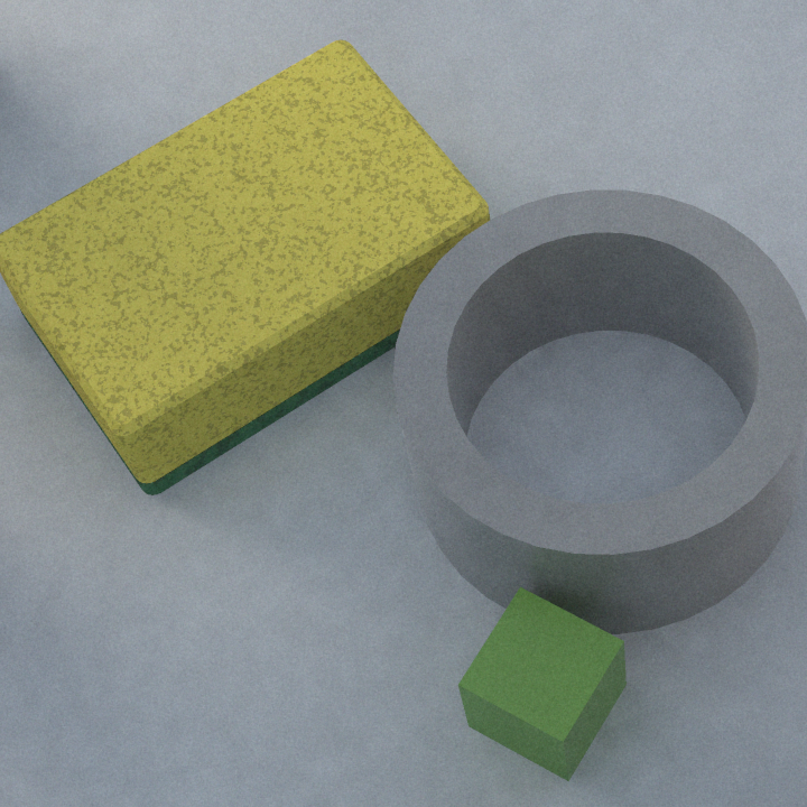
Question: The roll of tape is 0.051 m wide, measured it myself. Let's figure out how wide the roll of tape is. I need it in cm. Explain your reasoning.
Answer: Physical size ≈ 5.1 cm (given)
No estimate is needed, so the answer is 5.1 cm.
